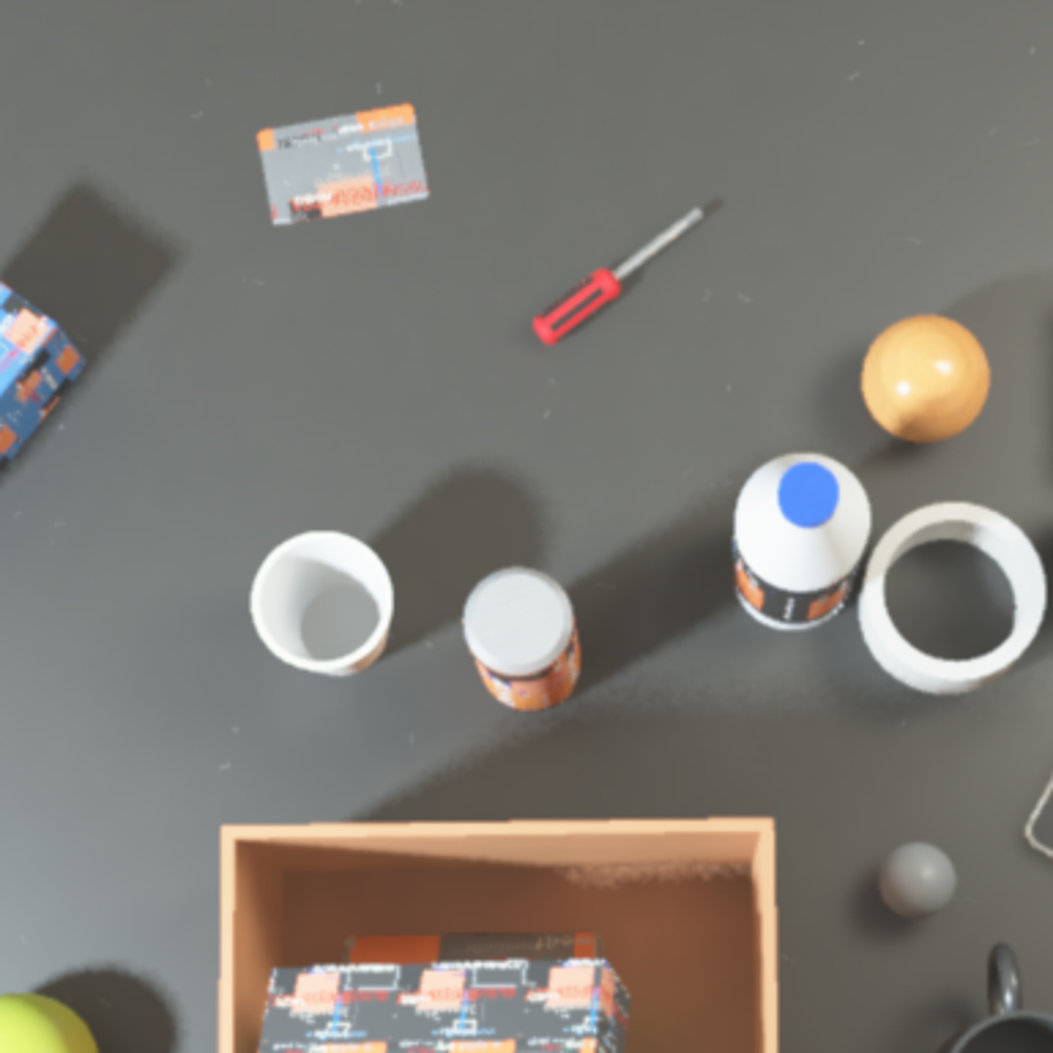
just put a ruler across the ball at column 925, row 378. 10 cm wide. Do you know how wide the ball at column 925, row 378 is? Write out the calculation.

Real size = 10.0 cm (your figure)
Answer: 10.0 cm
